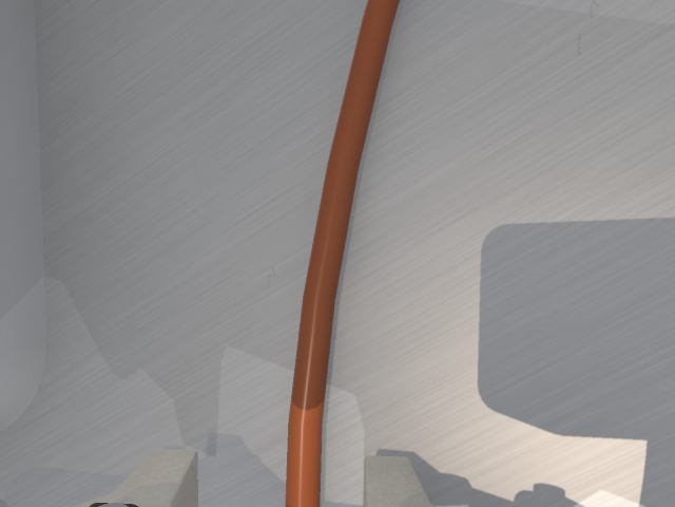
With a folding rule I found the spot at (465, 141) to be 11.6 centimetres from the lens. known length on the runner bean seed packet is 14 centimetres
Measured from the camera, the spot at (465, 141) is 11.6 centimetres away.
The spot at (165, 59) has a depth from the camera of 14.4 centimetres.
